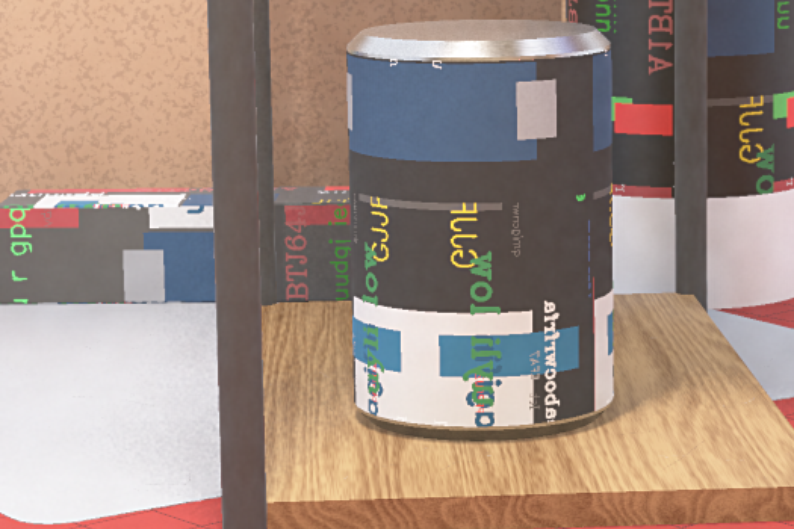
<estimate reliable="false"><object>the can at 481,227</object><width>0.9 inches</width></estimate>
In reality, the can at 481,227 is 2.8 inches wide.
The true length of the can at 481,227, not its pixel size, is 4.7 inches.
